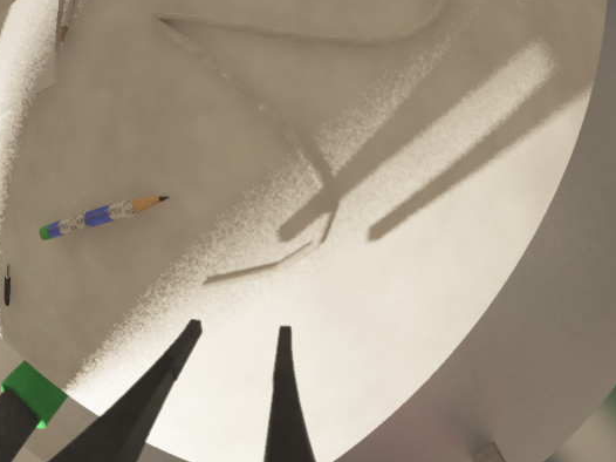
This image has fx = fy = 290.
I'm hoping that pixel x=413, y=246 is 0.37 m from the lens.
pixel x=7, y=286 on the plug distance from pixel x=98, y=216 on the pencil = 0.17 m
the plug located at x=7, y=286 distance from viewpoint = 0.17 m
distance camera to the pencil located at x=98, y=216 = 0.15 m
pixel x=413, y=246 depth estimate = 0.18 m
